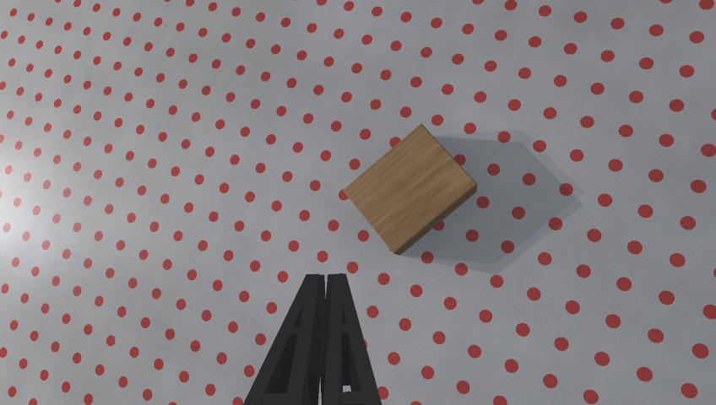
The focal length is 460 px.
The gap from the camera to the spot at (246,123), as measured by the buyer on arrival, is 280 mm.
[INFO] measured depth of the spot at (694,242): 213 mm
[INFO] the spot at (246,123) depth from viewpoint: 280 mm
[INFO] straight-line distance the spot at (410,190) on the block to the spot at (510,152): 59 mm
